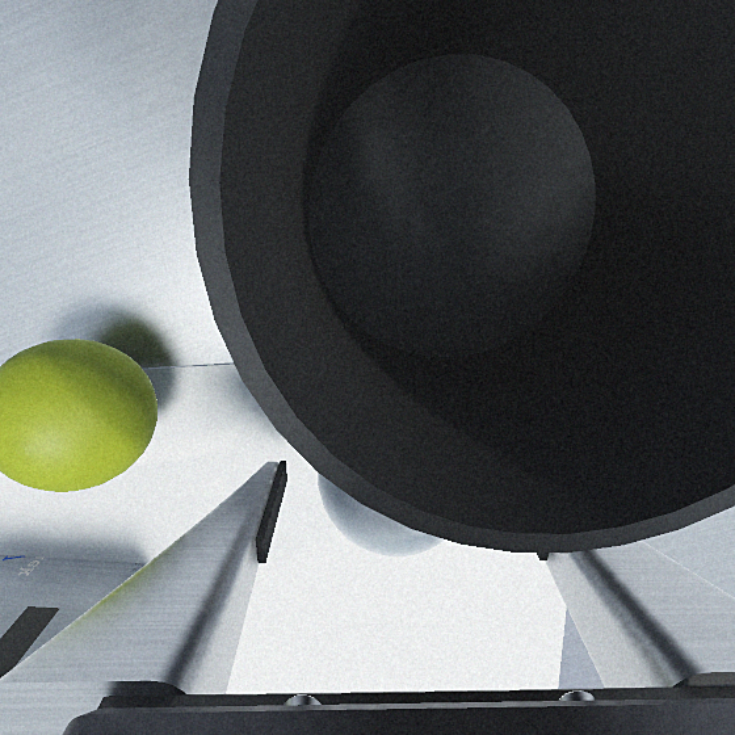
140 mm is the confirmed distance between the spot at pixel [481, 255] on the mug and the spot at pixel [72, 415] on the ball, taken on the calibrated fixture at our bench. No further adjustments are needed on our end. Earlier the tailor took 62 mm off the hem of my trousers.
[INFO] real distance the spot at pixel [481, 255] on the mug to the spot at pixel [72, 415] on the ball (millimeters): 140
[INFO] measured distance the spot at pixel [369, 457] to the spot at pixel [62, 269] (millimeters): 151
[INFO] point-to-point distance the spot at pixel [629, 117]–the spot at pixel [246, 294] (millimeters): 118
